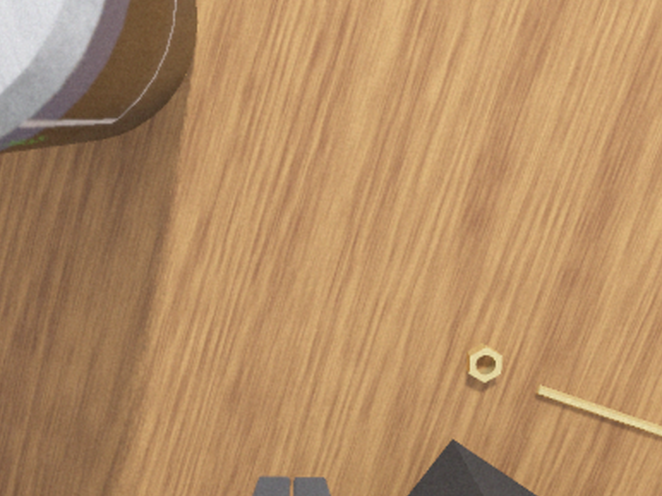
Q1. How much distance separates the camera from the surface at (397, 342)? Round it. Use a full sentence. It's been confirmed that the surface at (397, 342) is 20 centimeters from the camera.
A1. The distance between the lens and the surface at (397, 342) is 20 centimeters.

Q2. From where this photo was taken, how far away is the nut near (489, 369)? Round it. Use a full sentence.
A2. The distance from the camera to the nut near (489, 369) is 20 centimeters.

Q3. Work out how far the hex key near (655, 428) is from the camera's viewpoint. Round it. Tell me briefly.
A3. The depth of the hex key near (655, 428) is 21 centimeters.

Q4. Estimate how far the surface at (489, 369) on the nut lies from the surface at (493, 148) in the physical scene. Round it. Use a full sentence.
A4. A string stretched from the surface at (489, 369) on the nut to the surface at (493, 148) would measure 5 centimeters.

